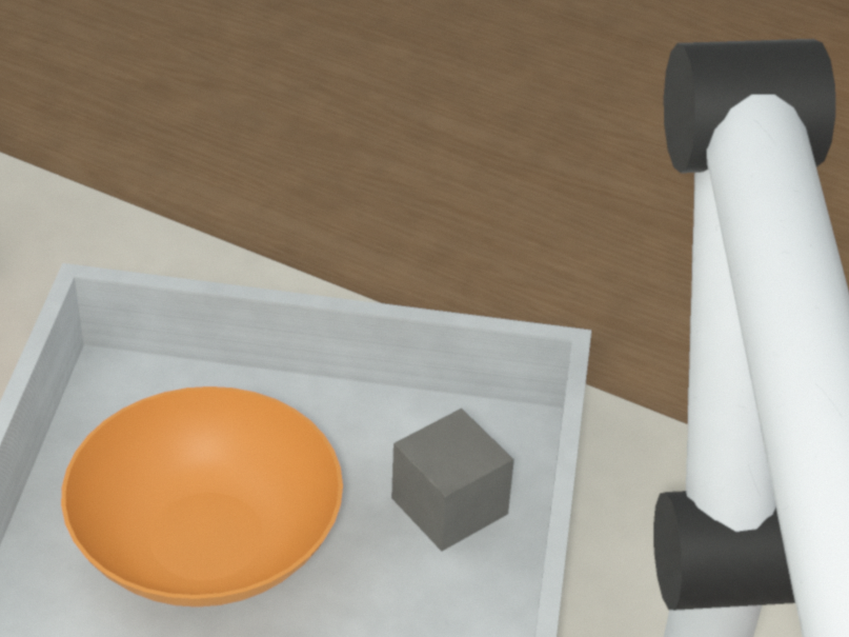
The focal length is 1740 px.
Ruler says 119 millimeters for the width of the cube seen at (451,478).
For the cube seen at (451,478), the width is 119 millimeters.
